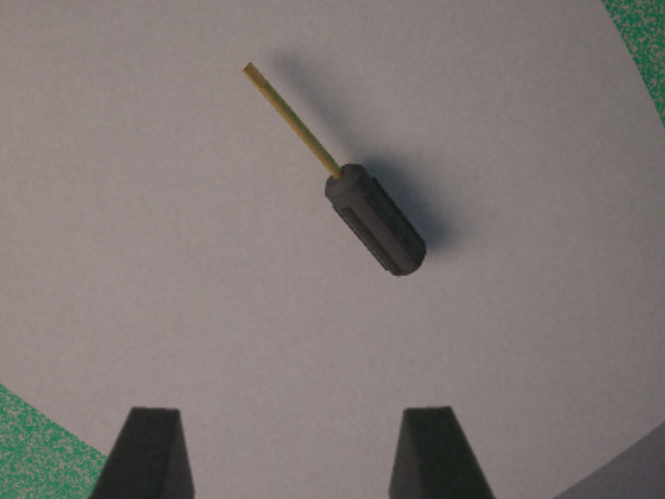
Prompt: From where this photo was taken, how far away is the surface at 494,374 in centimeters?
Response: 30 cm

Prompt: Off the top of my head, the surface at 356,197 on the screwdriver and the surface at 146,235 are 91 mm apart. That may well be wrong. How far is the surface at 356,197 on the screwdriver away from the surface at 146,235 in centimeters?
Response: 9.7 cm

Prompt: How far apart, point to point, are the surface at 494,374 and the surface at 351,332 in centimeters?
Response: 9.5 cm

